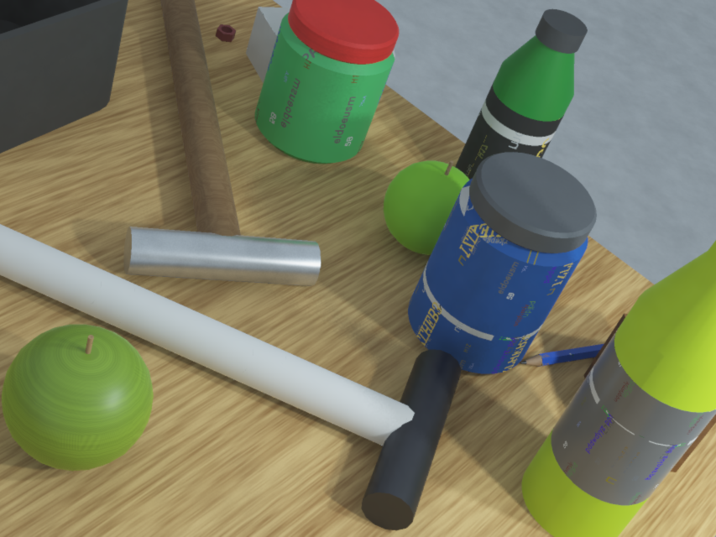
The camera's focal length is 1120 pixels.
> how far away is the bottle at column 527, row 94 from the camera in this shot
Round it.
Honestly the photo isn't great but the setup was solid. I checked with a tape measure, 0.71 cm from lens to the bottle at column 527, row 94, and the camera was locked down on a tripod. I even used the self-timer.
Roughly 0.71 m. The 0.71 cm figure must have the wrong number or unit.
